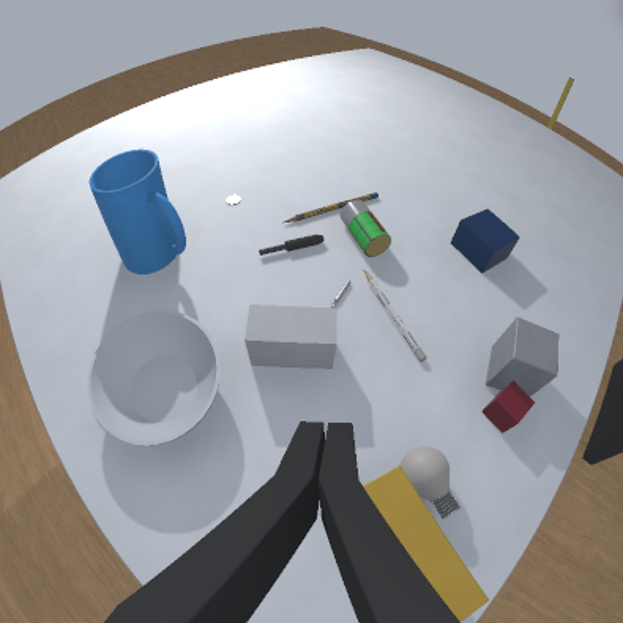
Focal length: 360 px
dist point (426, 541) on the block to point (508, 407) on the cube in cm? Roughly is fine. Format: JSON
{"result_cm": 14}
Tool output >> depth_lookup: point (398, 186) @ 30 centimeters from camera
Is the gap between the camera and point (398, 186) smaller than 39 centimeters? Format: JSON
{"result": true}
